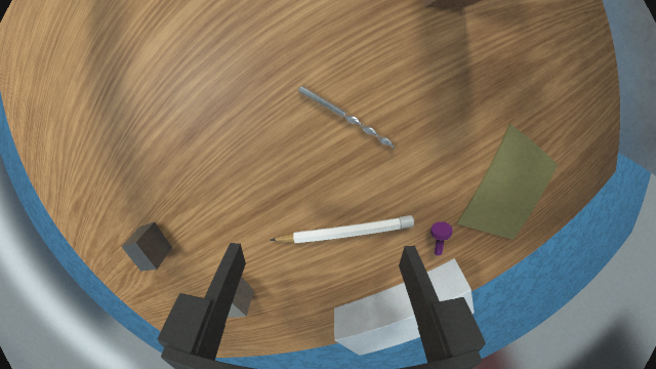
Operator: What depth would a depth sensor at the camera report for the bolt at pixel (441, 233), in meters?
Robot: 0.169
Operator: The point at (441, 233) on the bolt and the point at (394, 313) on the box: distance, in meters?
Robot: 0.094
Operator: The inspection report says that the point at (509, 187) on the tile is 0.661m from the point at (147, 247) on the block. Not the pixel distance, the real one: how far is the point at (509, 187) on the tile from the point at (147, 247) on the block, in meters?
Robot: 0.661
